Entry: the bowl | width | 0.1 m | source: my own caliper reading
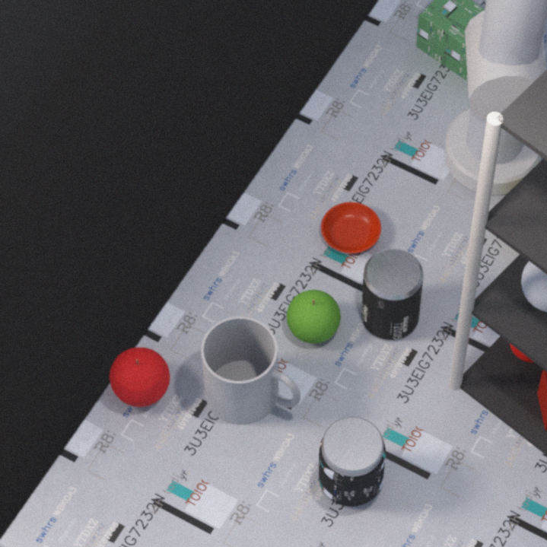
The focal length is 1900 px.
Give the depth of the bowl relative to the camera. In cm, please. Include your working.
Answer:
Real span ≈ 10.0 cm (as stated)
Endpoints: (321, 227), (380, 227)
Span in pixels = 380 − 321 = 59 px
Distance from the camera = focal length × real span ÷ span in pixels = 1900 × 10.0 ÷ 59 = 322.0 cm
